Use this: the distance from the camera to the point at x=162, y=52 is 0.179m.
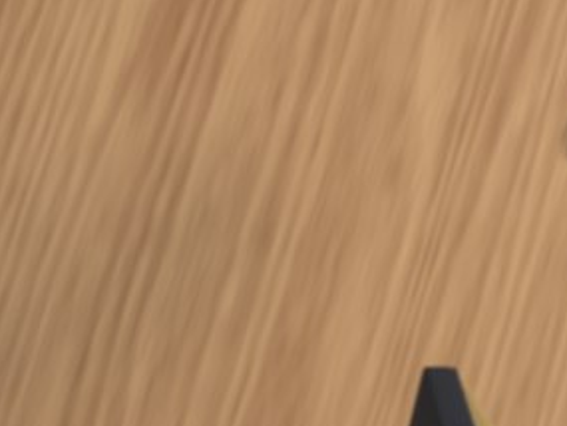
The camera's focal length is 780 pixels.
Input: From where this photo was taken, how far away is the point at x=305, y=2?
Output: The depth is 0.187m.
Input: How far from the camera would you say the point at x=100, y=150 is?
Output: Depth: 0.176m.
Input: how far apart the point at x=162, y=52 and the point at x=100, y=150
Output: I get 0.027m.
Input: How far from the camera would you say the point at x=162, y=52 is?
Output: The depth is 0.179m.
